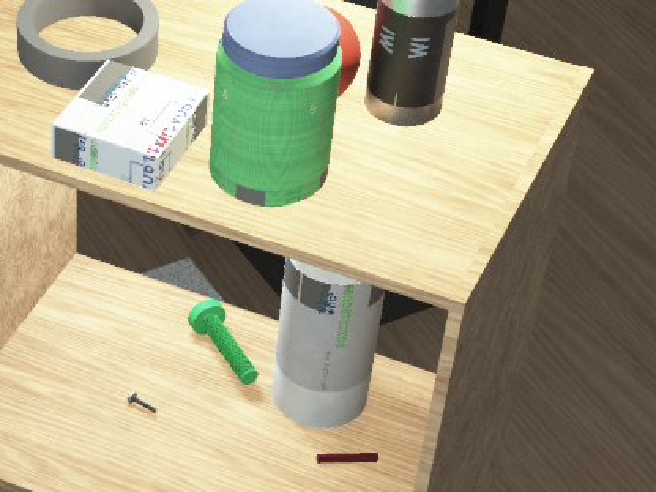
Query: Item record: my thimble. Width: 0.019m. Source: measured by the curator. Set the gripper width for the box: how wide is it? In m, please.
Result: Around 0.082m across.
